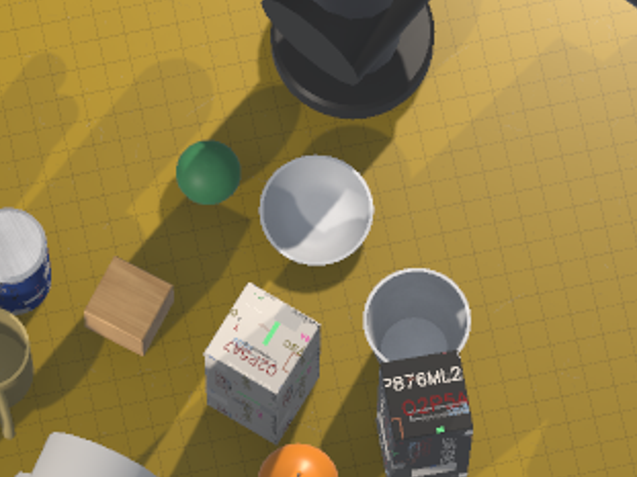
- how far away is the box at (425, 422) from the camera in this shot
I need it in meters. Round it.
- around 5.1m
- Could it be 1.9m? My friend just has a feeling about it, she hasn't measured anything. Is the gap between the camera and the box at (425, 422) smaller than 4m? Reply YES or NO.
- NO
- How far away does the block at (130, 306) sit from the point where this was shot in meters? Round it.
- around 5.3m
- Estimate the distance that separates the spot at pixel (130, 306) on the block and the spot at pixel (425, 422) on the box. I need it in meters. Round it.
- around 0.3m
